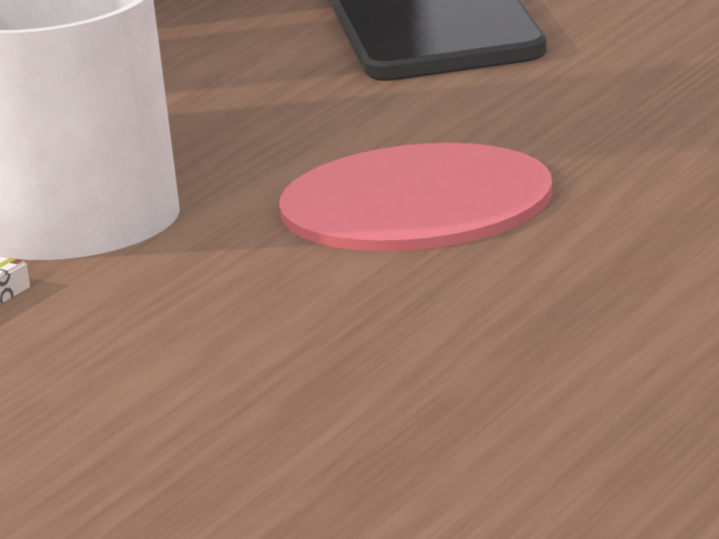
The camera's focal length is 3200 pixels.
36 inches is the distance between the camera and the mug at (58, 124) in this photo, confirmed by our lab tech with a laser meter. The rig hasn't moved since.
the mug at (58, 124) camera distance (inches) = 36
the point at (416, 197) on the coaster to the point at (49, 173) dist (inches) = 4
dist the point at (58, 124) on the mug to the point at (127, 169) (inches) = 1
